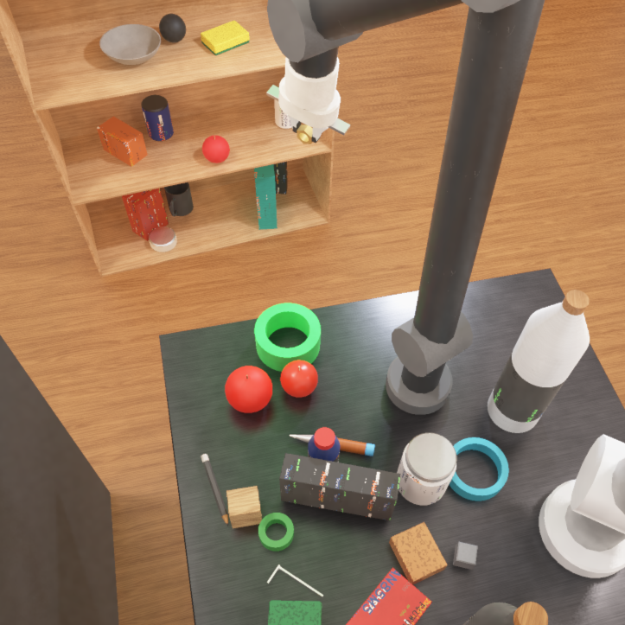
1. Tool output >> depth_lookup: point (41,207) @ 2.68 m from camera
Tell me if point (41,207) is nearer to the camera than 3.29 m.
yes
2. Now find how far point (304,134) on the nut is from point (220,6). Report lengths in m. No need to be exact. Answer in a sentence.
It comes to 1.17 m.
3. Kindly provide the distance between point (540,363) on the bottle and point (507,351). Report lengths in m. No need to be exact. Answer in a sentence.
I get 0.31 m.
